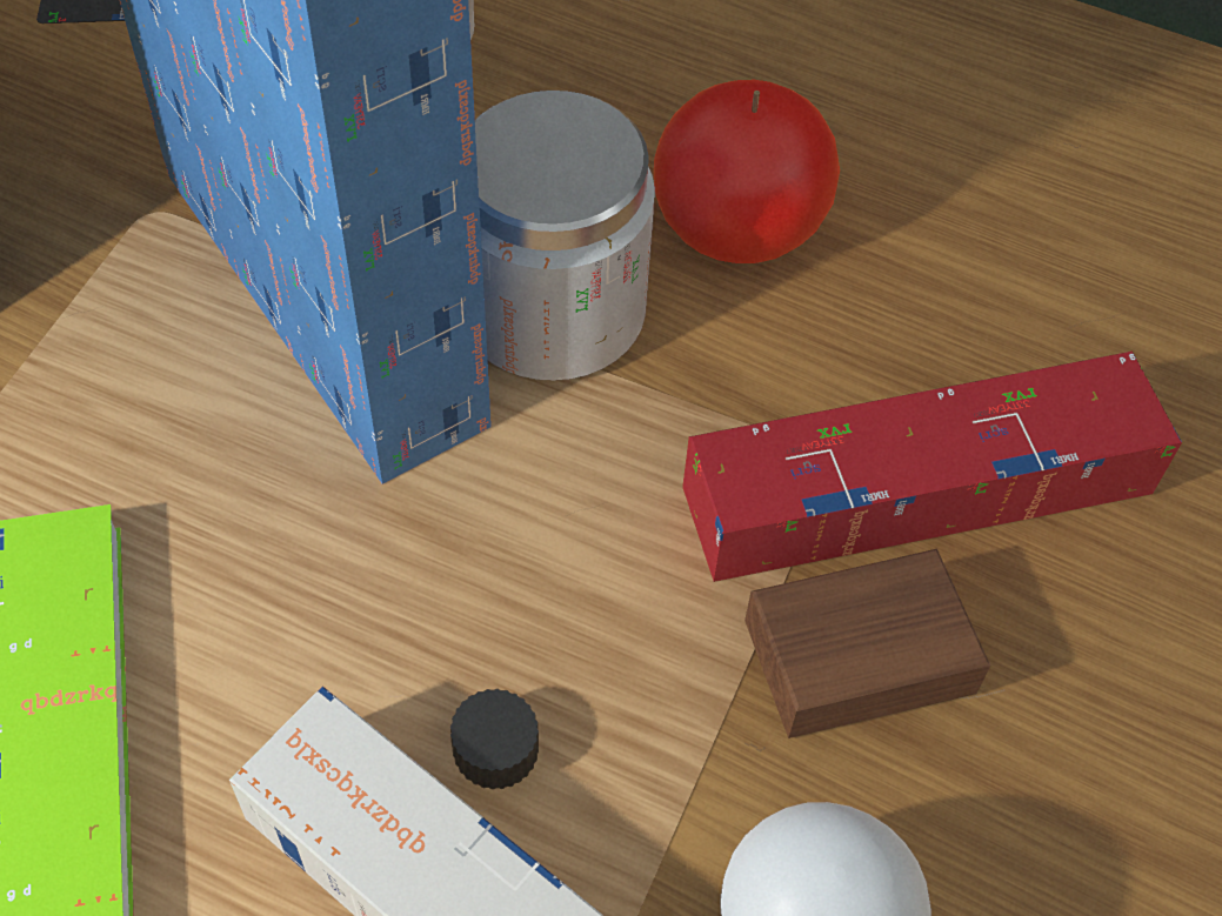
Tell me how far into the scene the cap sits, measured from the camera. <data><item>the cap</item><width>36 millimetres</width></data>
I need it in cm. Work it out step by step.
True span = 3.6 cm (from the question)
Opposite edges: (452, 739), (538, 739)
Span in the image = 538 - 452 = 86 px
Focal length ~ 1630 px
Distance from the camera = focal length * true span / span in the image = 1630 * 3.6 / 86 = 68.2 cm
